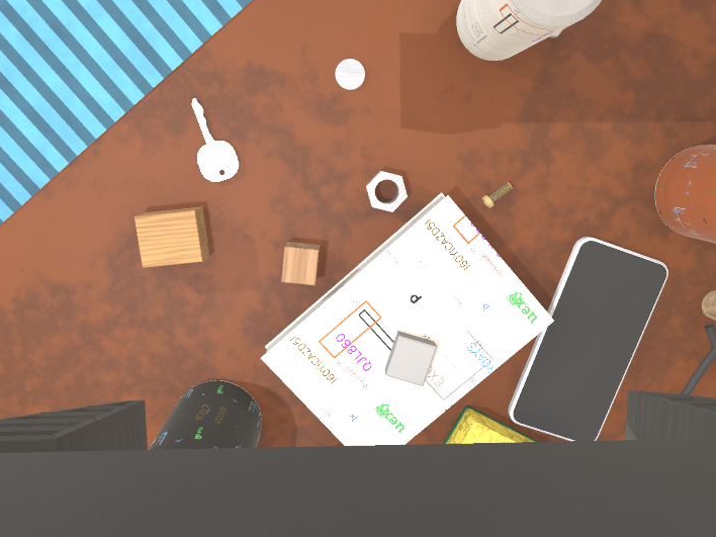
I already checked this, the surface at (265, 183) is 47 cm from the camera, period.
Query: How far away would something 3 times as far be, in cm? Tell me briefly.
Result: It works out to 141 cm.
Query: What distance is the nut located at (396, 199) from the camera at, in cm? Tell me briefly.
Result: 46.1 cm from the camera.
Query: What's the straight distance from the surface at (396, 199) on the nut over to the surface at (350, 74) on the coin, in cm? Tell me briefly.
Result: It comes to 9.5 cm.
